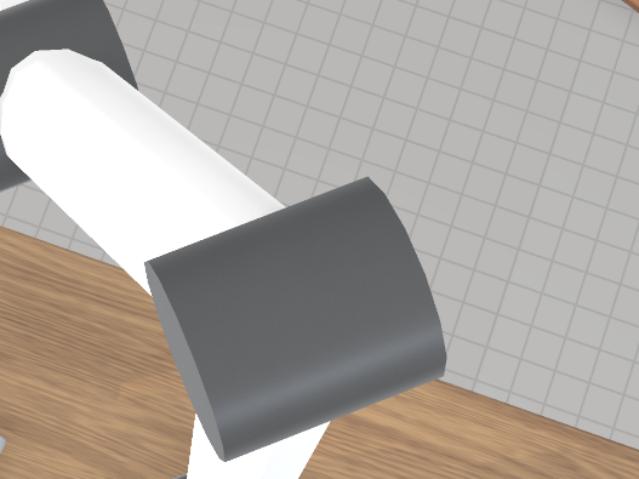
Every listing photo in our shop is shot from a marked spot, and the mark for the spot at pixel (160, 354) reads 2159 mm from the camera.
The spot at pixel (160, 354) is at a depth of 2159 mm.
